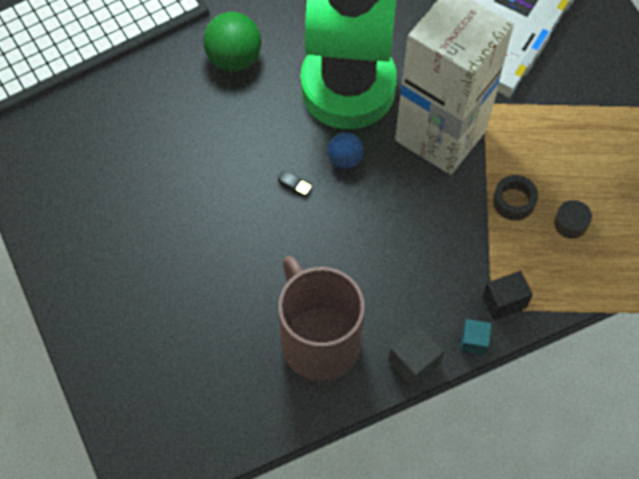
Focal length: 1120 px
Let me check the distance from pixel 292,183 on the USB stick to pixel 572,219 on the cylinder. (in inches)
roughly 12.1 inches
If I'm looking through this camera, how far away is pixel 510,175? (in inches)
roughly 48.4 inches
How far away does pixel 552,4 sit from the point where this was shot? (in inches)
roughly 52.5 inches
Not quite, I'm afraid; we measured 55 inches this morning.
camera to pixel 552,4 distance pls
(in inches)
55 inches
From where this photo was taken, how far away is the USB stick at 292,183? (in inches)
roughly 51 inches
